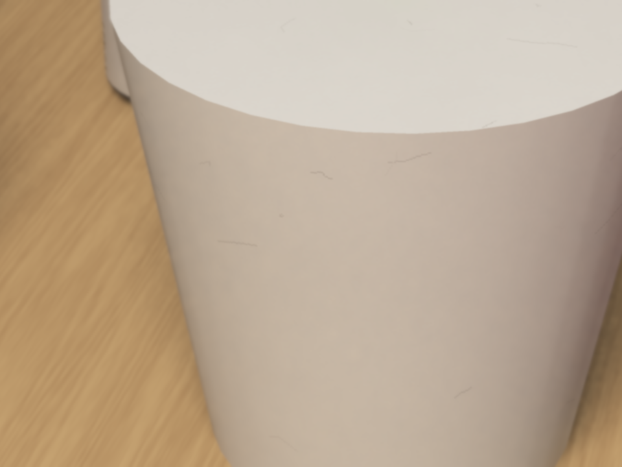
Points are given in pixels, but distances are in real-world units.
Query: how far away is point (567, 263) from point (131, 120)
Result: 22 cm
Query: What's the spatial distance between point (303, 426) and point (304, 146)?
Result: 7.6 cm
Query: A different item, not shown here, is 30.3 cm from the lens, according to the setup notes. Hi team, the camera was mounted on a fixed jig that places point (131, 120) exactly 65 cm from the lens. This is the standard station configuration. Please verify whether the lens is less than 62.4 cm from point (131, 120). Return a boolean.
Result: False
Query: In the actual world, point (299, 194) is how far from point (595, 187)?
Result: 6.2 cm
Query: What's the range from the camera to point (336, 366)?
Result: 45.5 cm
